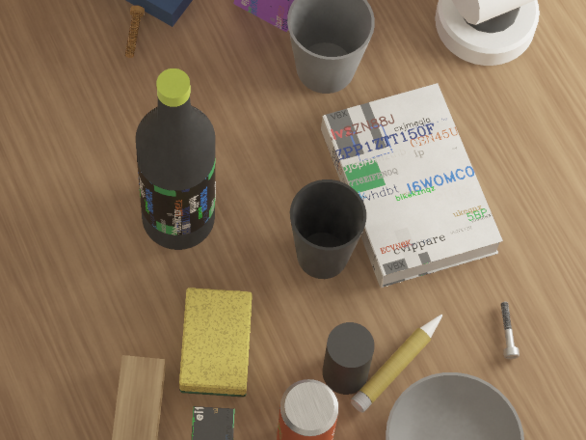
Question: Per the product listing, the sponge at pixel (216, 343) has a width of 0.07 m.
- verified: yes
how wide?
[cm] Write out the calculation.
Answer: Actual size ≈ 7.0 cm, as given
So the width is 7.0 cm.
